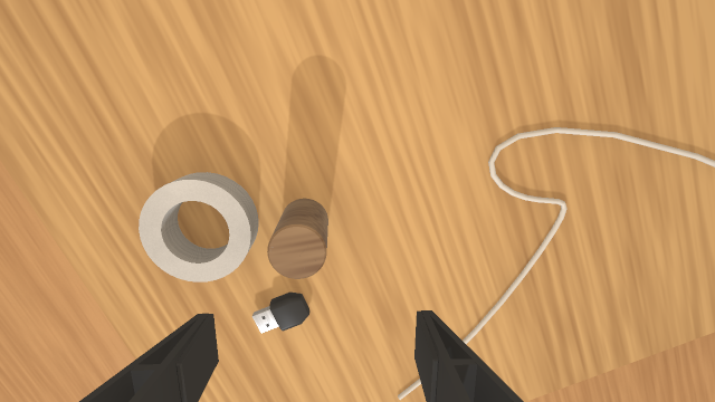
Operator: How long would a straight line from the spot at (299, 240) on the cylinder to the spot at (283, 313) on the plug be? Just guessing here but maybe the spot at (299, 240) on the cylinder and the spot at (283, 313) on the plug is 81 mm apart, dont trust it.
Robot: I get 67 mm.
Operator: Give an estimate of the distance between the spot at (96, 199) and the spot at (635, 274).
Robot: The distance is about 306 mm.
